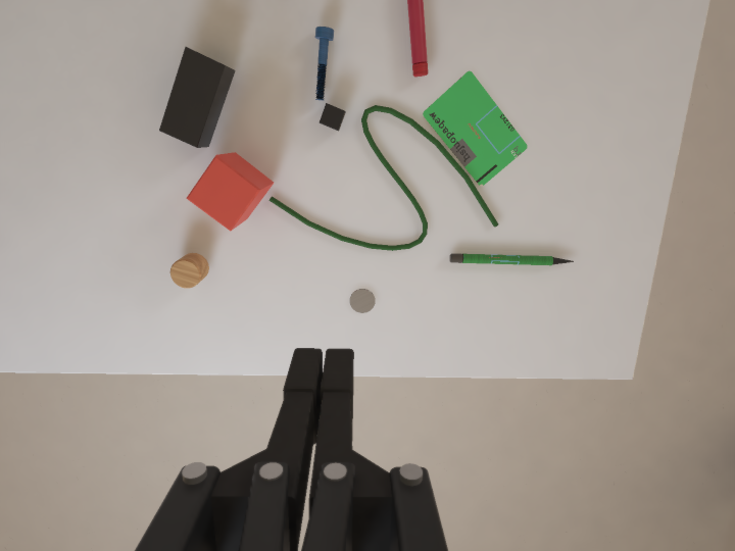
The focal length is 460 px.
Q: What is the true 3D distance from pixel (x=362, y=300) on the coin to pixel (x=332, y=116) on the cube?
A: Around 173 mm.
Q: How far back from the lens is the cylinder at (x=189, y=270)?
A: Around 422 mm.
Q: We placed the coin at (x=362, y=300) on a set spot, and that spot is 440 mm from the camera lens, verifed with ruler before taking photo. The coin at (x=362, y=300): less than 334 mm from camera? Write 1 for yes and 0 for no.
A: 0
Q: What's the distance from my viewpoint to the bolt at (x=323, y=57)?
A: Around 370 mm.
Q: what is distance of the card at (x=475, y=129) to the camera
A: Around 397 mm.
